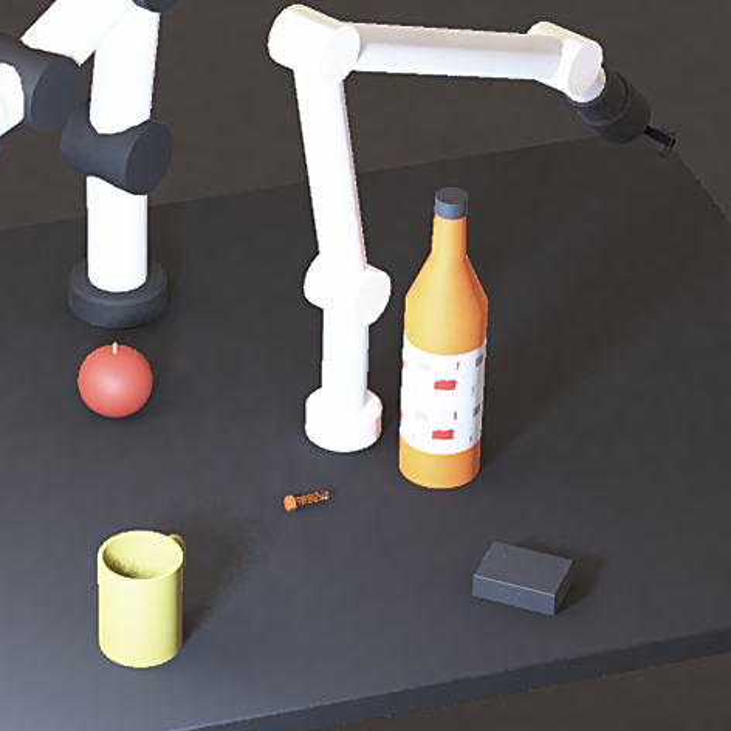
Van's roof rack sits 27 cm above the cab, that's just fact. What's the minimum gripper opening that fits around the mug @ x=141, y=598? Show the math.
Distance from the camera ≈ 348.2 cm
Edge pixels: (99, 599), (181, 599)
Apparent size = 181 − 99 = 82 px
Focal length ≈ 3940 px
Real size = distance from the camera × apparent size / focal length = 348.2 × 82 / 3940 = 7.2 cm
